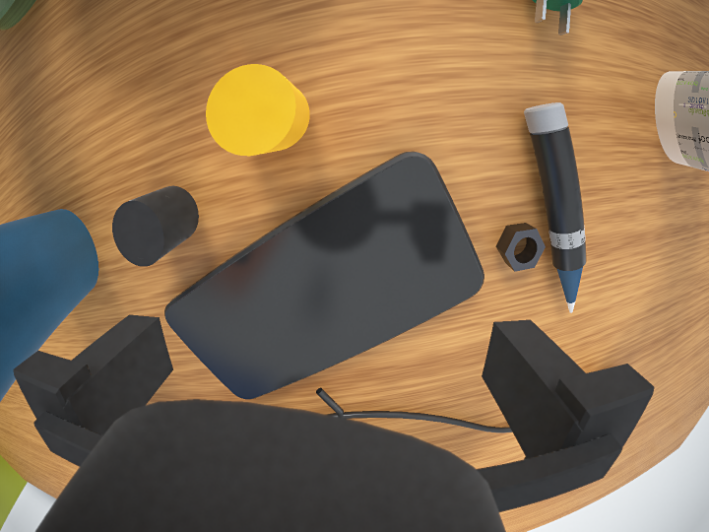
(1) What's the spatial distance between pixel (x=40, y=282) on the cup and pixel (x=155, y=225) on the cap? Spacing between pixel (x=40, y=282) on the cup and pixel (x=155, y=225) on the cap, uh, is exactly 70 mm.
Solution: 70 mm
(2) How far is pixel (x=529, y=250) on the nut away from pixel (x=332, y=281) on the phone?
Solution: 94 mm
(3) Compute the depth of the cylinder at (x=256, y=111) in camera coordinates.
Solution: 83 mm
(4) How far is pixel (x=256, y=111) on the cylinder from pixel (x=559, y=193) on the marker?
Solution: 121 mm
